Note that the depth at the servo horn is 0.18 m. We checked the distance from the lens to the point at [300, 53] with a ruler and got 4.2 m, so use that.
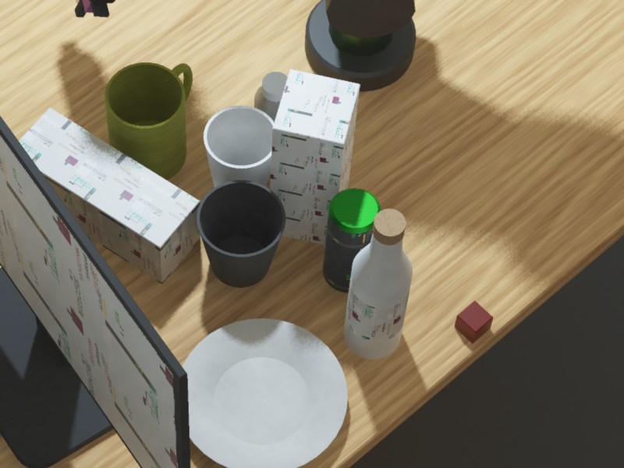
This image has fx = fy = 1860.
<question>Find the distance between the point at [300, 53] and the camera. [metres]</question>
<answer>4.2</answer>
